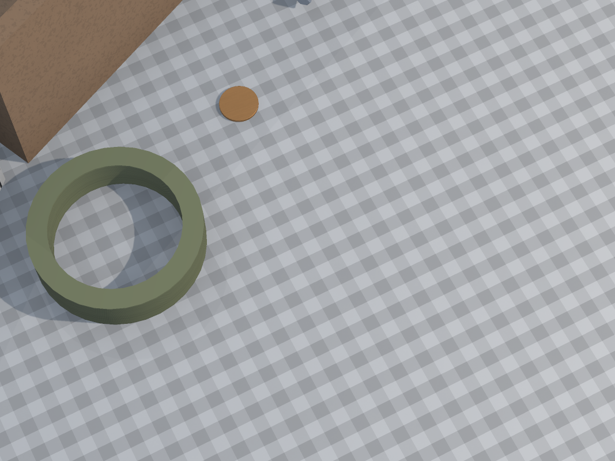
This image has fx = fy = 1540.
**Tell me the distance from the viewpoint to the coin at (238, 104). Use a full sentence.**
Seen from the camera, the coin at (238, 104) lies at a depth of 92.1 cm.

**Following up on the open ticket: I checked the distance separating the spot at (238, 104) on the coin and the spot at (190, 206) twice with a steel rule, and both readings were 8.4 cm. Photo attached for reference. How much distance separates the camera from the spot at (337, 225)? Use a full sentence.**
In camera coordinates, the spot at (337, 225) has a depth of 88.7 cm.

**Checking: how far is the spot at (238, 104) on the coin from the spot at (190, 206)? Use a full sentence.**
The distance from the spot at (238, 104) on the coin to the spot at (190, 206) is 8.4 cm.

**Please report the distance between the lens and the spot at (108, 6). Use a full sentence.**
The camera depth at the spot at (108, 6) is 87.3 cm.

